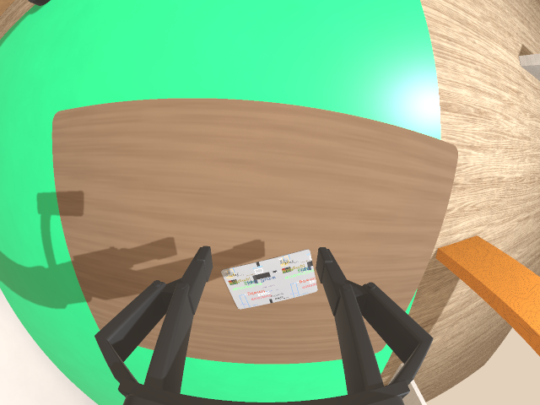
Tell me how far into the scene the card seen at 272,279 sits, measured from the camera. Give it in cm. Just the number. 20.6
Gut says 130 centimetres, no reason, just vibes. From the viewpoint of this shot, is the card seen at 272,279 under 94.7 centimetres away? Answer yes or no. yes
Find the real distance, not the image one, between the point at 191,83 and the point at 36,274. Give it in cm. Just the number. 37.8
